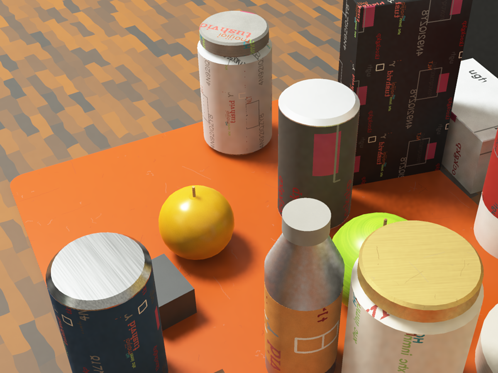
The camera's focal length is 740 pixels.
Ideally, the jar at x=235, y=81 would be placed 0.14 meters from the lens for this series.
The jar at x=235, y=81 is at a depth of 0.68 meters.
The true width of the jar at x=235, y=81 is 0.07 meters.
